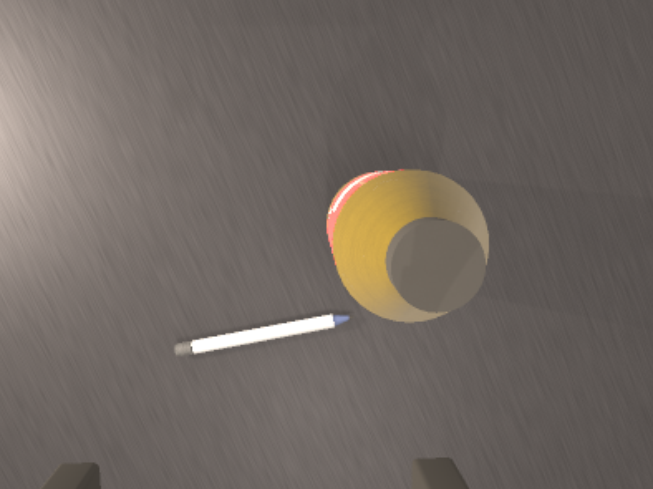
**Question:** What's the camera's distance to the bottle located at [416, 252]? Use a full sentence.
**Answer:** Relative to the camera, the bottle located at [416, 252] sits at a depth of 17.7 cm.

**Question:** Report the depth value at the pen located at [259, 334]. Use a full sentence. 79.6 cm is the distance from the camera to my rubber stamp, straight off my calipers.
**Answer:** The depth at the pen located at [259, 334] is 33.2 cm.

